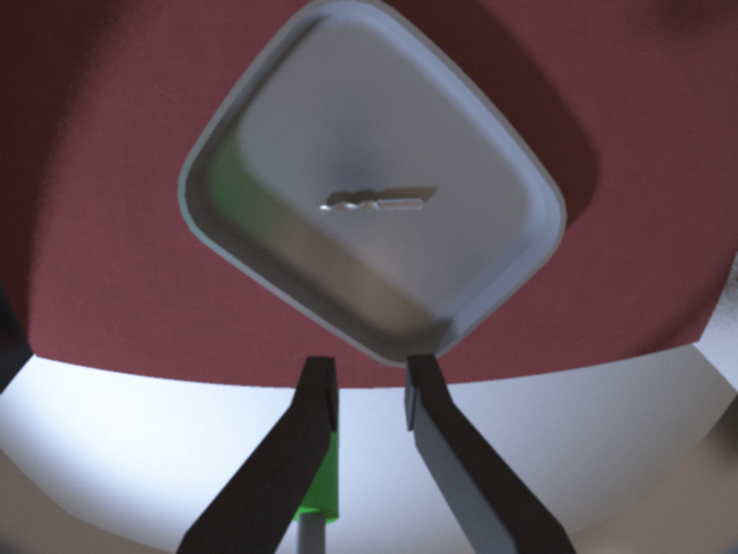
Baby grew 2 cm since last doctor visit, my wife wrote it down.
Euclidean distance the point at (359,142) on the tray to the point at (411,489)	198 cm
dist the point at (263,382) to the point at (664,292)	48 cm
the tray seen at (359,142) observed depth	21 cm
